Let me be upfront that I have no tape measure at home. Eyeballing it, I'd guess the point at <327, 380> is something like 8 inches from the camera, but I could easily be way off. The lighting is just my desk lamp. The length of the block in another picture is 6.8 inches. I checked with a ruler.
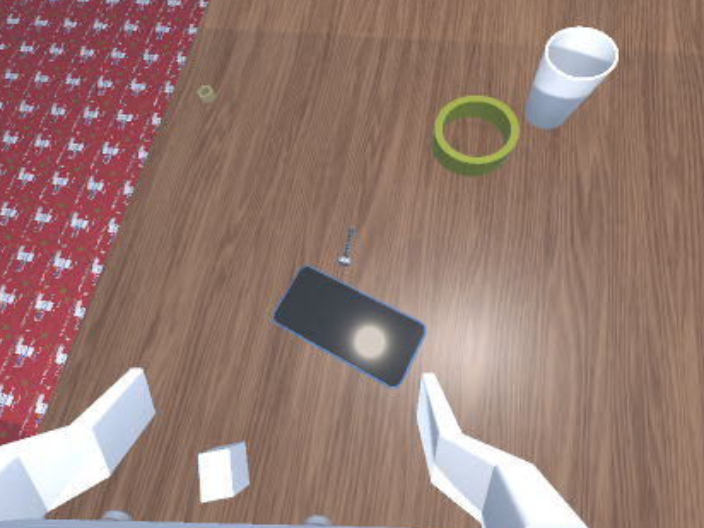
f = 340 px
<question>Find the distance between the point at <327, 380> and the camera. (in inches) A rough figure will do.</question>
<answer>13 inches</answer>
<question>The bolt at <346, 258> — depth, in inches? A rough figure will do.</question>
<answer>15 inches</answer>
